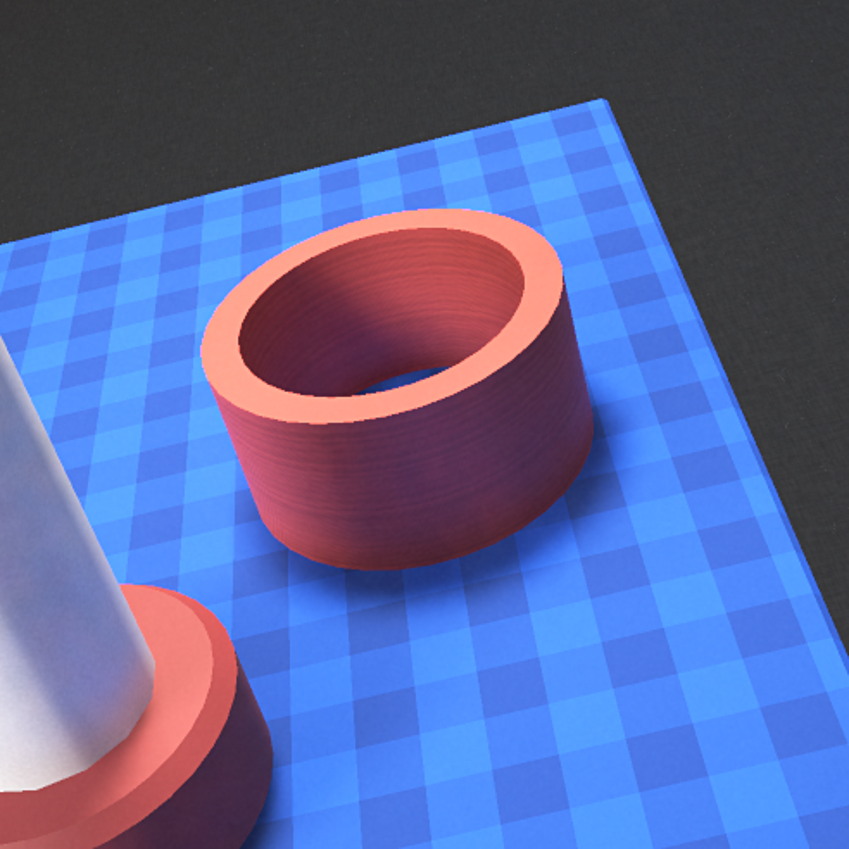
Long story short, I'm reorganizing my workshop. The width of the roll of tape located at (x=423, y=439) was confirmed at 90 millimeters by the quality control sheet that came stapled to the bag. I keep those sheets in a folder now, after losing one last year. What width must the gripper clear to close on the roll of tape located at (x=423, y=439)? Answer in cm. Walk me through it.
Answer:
Actual size ~ 9.0 cm (as stated)
There's nothing to calculate: the width is 9.0 cm.
